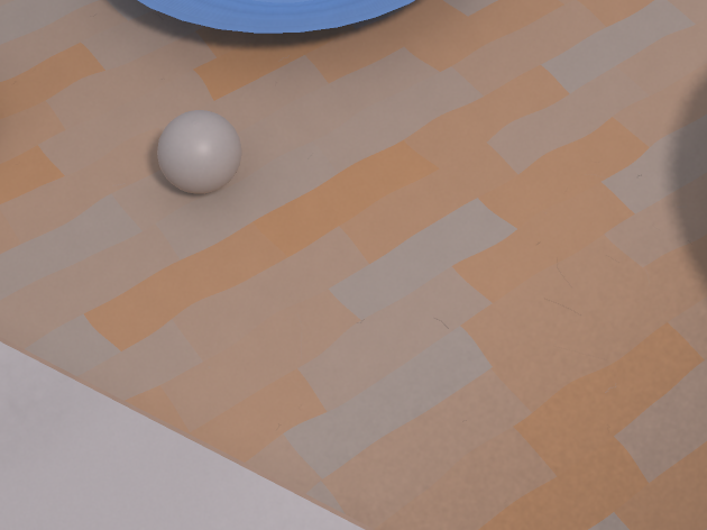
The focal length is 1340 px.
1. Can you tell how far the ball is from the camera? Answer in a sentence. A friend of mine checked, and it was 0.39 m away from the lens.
The depth of the ball is 0.39 m.
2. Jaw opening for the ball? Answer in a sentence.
Width-wise, the ball comes in at 0.024 m.
